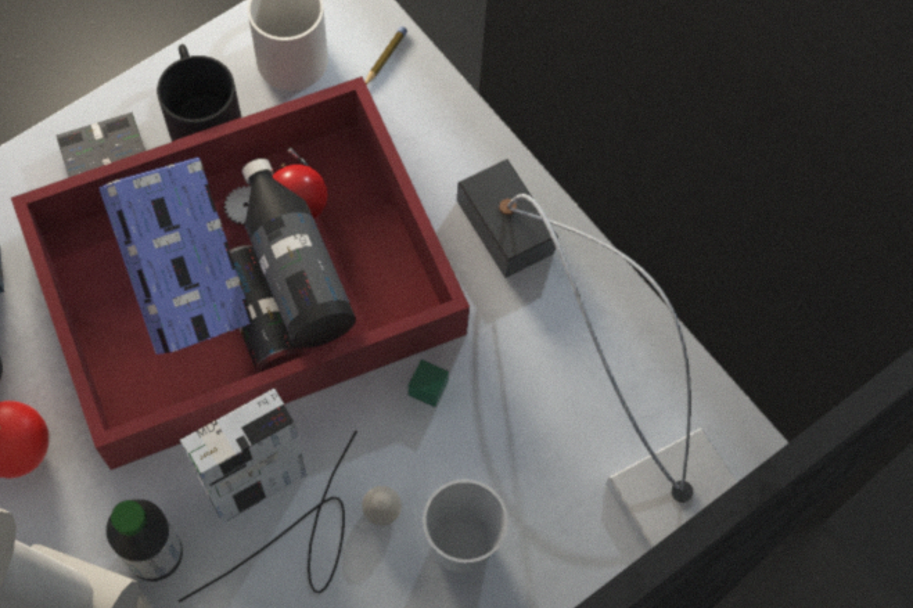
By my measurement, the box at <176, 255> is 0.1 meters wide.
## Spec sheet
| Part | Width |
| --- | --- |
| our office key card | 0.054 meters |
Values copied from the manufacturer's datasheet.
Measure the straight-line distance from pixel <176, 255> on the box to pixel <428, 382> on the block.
0.28 meters
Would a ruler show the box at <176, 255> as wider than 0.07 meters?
Yes.
